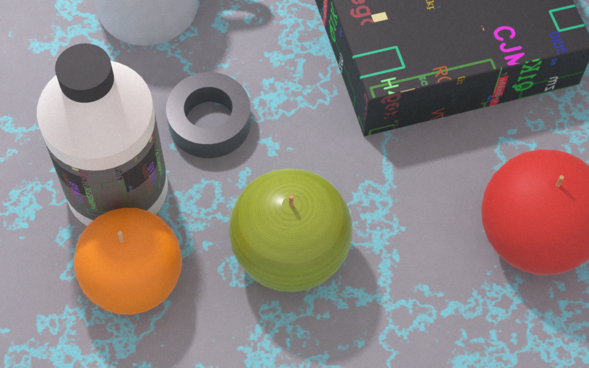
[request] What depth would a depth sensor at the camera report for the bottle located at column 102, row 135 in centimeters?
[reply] 62.2cm
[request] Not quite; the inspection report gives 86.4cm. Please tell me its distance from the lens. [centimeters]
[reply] 86.4cm
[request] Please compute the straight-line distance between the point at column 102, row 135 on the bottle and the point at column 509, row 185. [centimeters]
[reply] 33.1cm
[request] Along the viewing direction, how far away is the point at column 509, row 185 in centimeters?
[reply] 92.2cm
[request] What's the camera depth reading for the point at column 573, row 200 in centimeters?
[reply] 90.5cm
